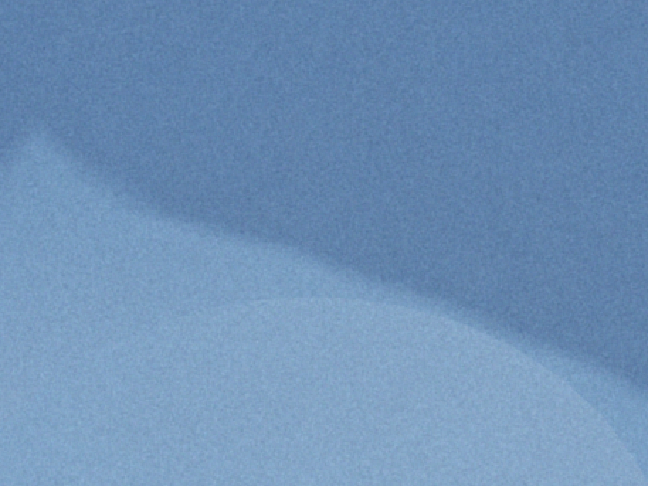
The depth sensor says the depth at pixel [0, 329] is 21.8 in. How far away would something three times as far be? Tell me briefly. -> That would be 65.4 in.
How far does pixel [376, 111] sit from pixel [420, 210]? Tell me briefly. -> The segment joining pixel [420, 210] and pixel [376, 111] has a length of 0.5 in.
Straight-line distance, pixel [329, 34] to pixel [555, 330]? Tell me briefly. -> Taking depth into account, pixel [329, 34] and pixel [555, 330] are 1.6 in apart.
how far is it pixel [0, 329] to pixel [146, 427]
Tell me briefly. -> The segment joining pixel [0, 329] and pixel [146, 427] has a length of 0.8 in.
